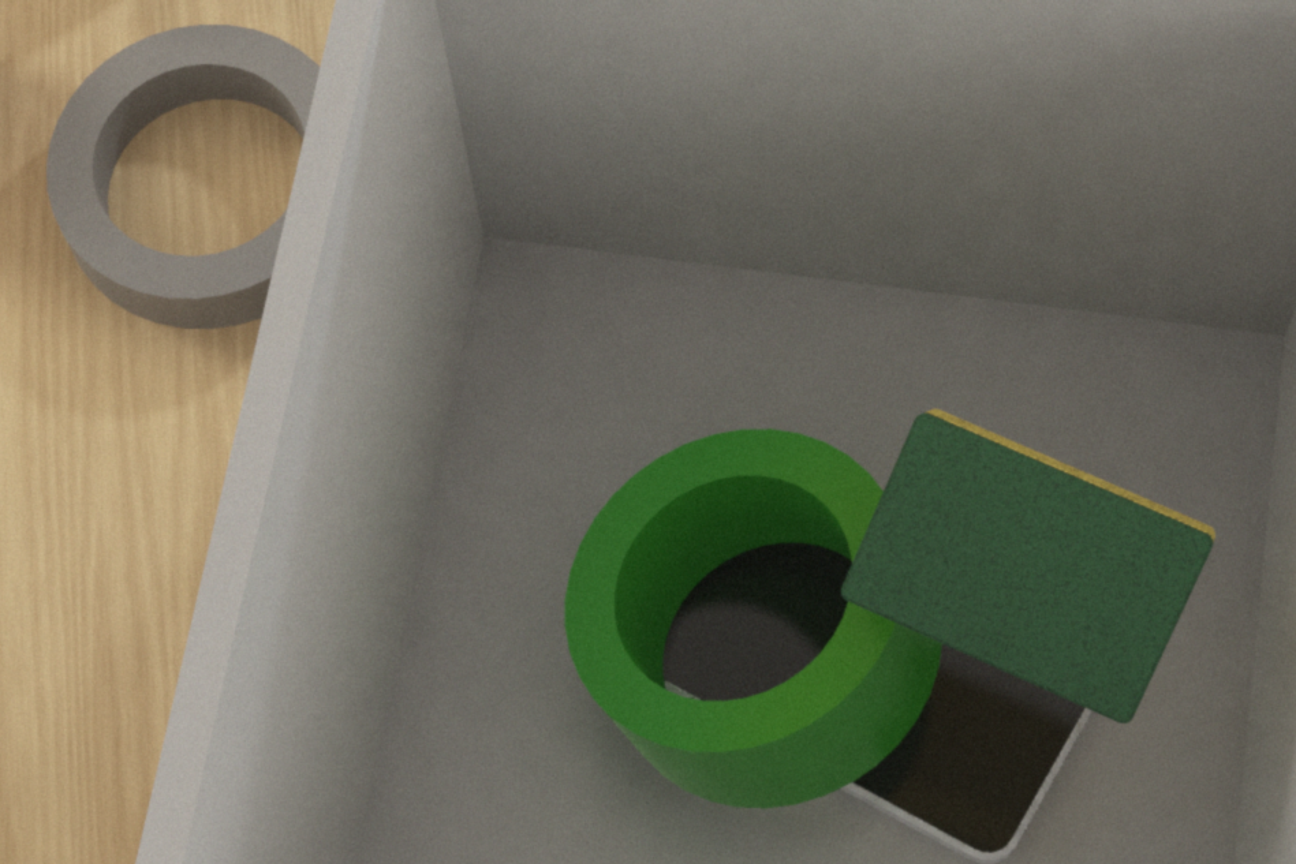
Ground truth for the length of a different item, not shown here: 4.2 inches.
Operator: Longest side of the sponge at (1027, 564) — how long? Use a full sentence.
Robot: The span of the sponge at (1027, 564) along its longest direction is 3.5 inches.
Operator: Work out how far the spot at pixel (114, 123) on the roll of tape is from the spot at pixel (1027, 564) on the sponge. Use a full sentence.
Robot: As the crow flies, the spot at pixel (114, 123) on the roll of tape to the spot at pixel (1027, 564) on the sponge is 15.2 inches.
